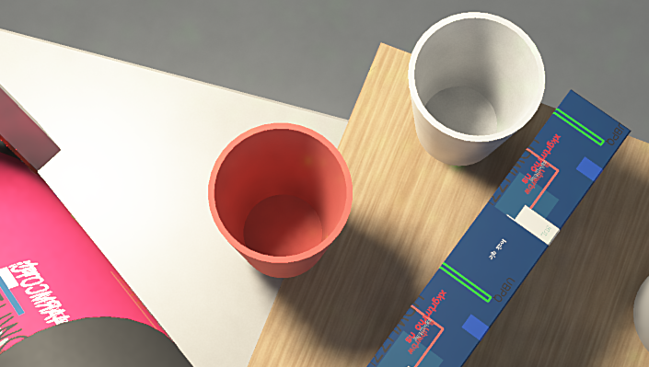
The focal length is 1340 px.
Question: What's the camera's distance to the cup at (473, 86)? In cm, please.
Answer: 75.4

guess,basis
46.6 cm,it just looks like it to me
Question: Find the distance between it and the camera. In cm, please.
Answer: 75.4

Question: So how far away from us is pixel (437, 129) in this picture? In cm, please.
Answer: 67.1

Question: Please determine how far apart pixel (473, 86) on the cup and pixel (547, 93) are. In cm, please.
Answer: 72.6

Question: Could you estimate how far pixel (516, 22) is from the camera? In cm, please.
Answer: 148.2

